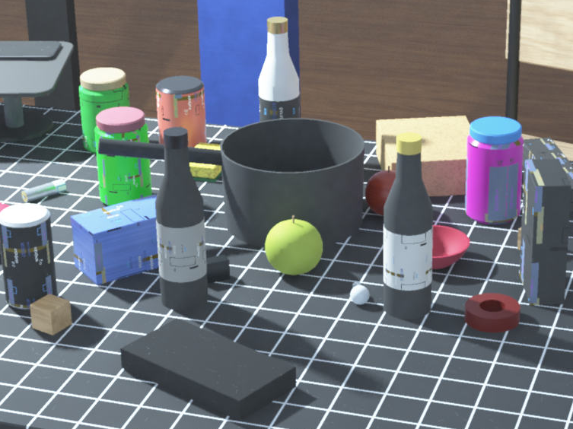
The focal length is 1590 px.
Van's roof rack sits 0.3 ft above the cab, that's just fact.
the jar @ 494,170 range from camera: 7.1 ft
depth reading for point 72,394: 6 ft
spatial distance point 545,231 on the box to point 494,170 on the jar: 0.8 ft
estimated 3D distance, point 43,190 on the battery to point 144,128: 0.6 ft
